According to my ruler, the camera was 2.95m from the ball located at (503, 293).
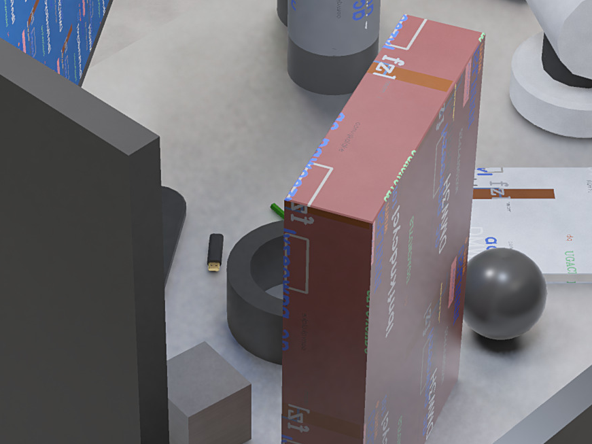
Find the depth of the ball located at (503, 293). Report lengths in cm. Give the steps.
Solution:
Depth ≈ 295.0 cm, as given
There's nothing to calculate: the depth is 295.0 cm.
